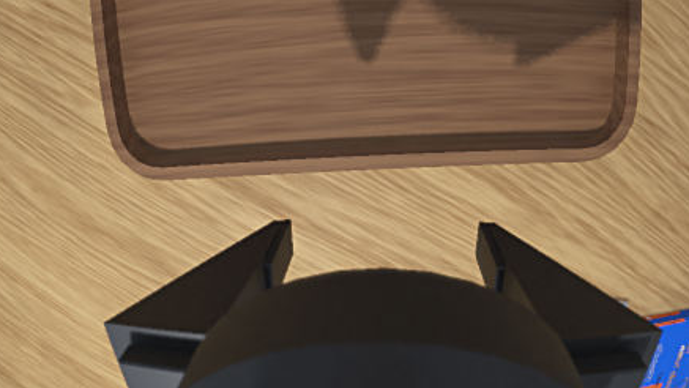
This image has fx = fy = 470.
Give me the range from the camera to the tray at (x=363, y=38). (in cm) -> About 22.2 centimetres.
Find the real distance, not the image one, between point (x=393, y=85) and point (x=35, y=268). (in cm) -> Approximately 28.6 centimetres.
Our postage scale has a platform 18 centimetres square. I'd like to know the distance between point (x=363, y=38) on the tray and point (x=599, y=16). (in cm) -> Close to 12.6 centimetres.
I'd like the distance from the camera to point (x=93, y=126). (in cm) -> It's roughly 25.1 centimetres from the lens.
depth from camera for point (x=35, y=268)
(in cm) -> Looks like 29.4 centimetres.
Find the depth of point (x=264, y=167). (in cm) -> Roughly 23.4 centimetres from the viewpoint.
